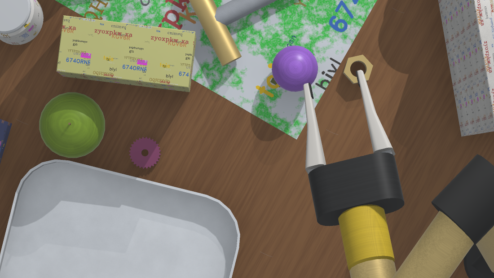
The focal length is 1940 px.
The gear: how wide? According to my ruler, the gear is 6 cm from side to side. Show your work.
Actual size = 6.0 cm, as given
There's nothing to calculate: the width is 6.0 cm.
